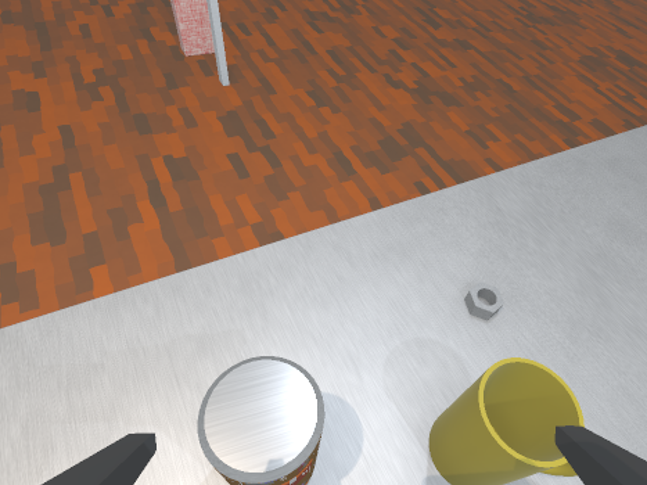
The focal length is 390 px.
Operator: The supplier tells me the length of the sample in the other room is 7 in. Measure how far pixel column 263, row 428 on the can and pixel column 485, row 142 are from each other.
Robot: 73.8 in
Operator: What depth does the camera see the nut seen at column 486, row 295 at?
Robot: 15.6 in
